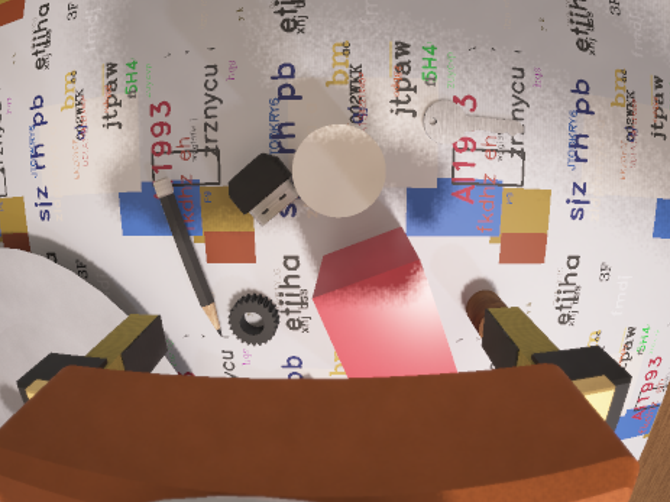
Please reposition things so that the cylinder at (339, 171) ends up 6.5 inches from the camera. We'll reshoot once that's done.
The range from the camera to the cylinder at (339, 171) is 5.4 inches.
